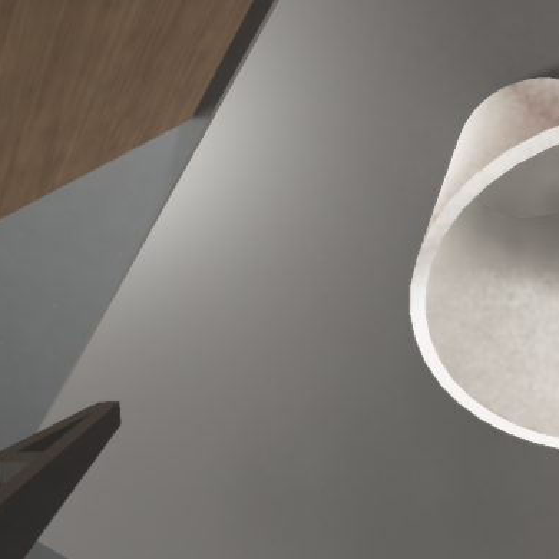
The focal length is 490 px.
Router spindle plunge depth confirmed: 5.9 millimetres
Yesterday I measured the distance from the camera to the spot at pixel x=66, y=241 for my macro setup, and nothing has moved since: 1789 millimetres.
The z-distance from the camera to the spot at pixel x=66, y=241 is 1789 millimetres.
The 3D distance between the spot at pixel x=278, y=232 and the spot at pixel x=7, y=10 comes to 464 millimetres.
